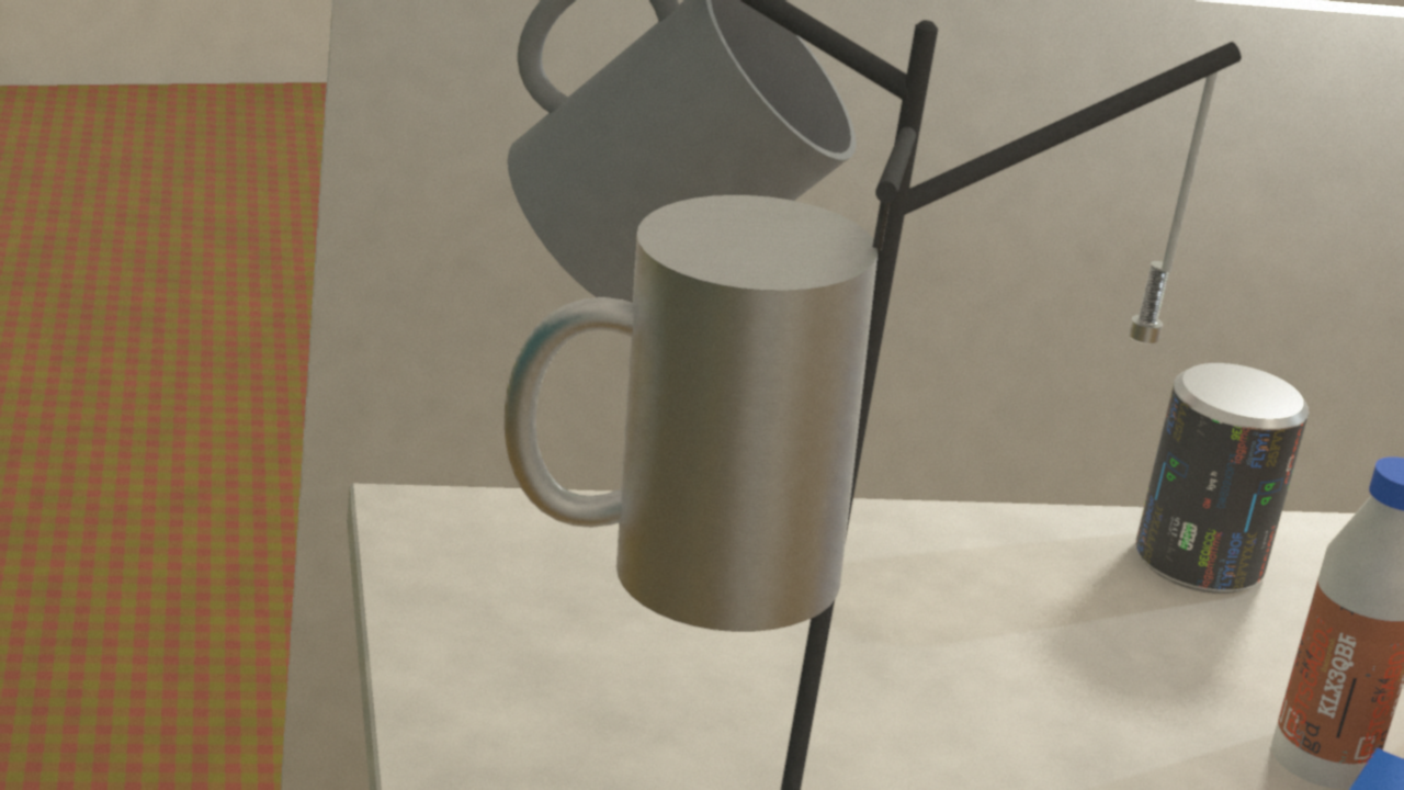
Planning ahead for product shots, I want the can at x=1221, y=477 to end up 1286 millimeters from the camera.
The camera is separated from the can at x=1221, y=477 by 1311 millimeters.
